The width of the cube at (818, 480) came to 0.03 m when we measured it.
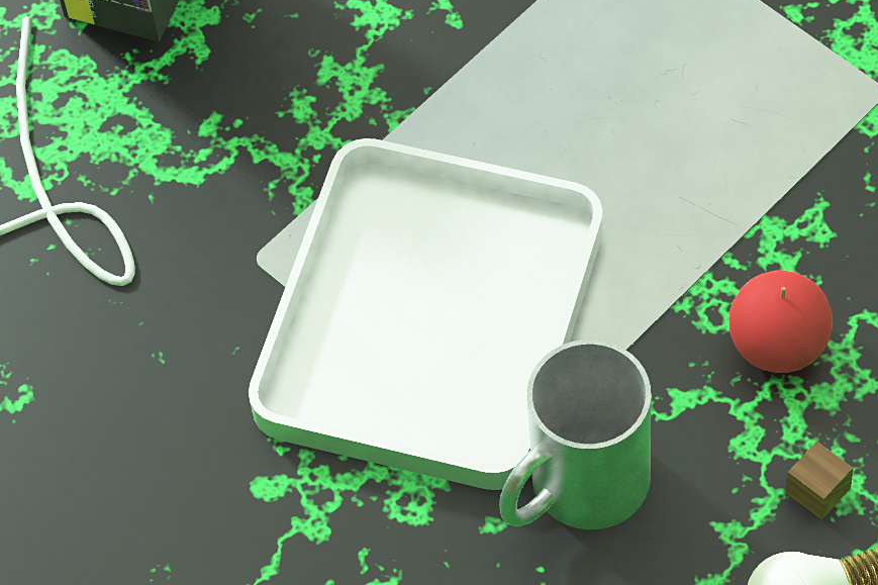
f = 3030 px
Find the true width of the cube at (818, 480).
0.03 m
